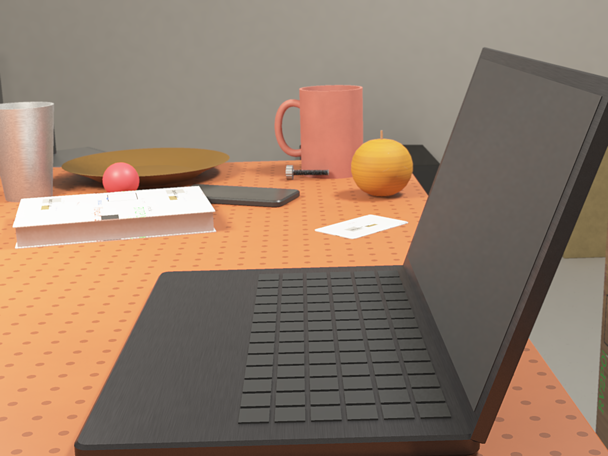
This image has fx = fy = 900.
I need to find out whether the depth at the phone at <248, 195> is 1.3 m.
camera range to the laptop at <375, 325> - 0.604 m.
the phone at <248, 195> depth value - 1.043 m.
